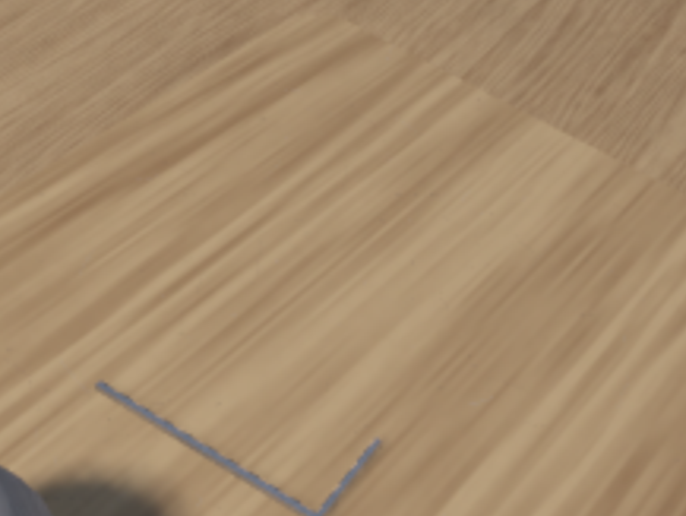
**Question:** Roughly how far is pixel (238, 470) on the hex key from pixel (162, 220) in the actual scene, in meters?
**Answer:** 0.107 meters

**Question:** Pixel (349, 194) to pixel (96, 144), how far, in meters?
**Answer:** 0.099 meters

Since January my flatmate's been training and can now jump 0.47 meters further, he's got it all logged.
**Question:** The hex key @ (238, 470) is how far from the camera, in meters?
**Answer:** 0.271 meters

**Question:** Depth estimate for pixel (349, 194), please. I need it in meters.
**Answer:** 0.345 meters

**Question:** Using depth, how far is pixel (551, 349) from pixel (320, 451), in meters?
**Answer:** 0.078 meters

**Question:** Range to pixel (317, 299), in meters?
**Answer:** 0.314 meters

